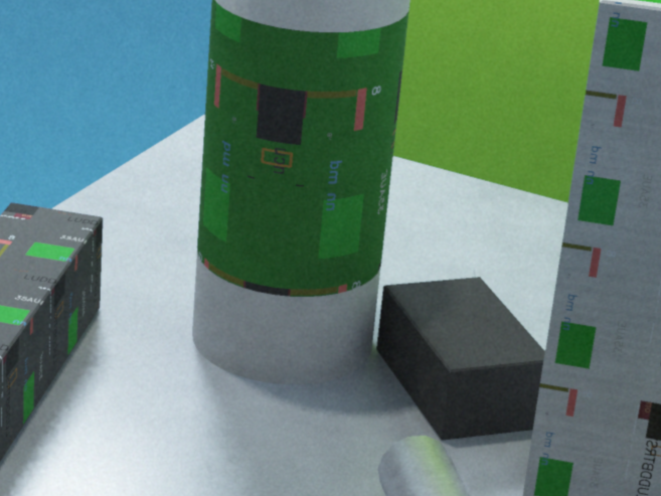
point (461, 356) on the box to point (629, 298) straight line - 12.2 centimetres
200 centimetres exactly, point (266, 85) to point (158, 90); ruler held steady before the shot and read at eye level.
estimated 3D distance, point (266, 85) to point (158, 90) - 200 centimetres
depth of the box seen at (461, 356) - 71.2 centimetres
